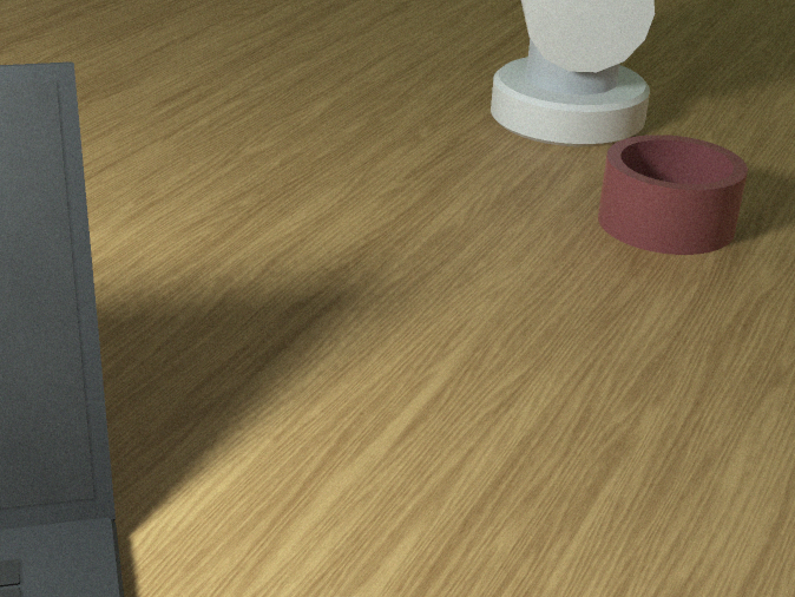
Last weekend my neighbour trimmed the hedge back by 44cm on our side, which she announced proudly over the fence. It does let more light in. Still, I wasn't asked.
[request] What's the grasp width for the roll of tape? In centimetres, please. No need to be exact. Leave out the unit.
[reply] 9
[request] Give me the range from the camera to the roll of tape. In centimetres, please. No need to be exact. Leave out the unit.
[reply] 86
